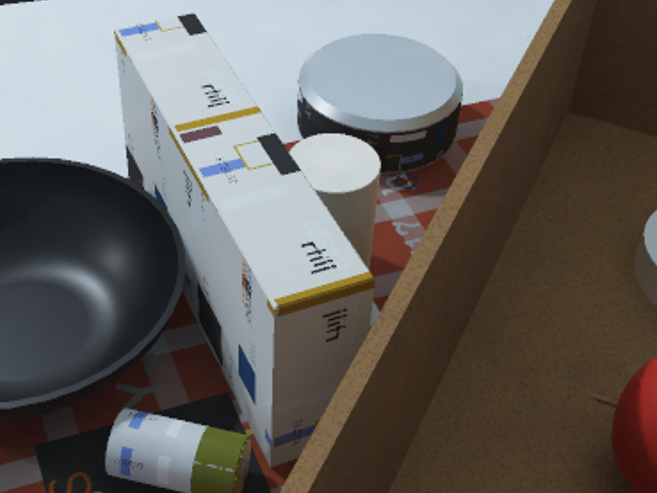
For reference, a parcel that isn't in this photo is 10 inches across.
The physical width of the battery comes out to 1 inch.
